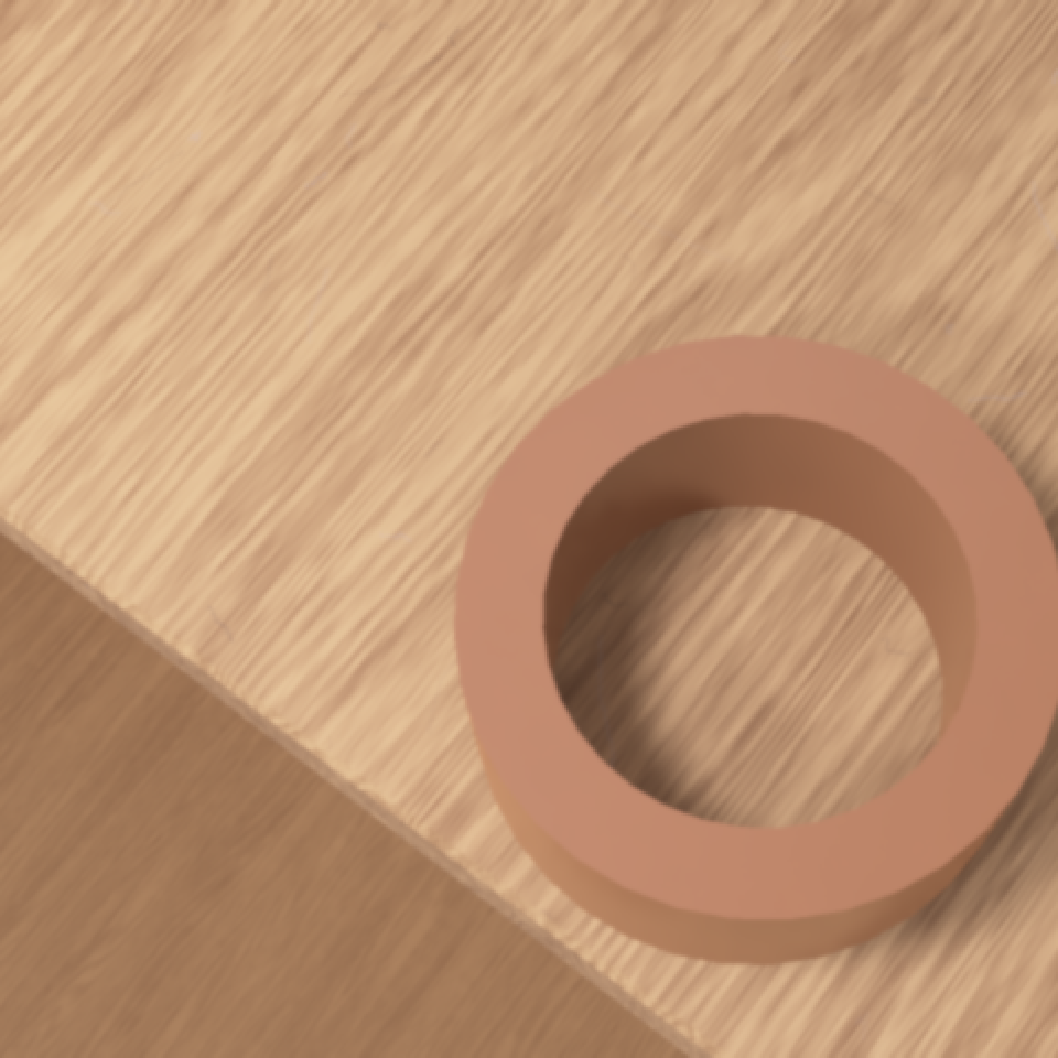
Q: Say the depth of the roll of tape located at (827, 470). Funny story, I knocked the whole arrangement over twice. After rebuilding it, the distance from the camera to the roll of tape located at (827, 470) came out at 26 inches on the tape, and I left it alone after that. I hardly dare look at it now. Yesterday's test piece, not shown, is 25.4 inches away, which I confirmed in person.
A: I'll go with the given 26 inches.
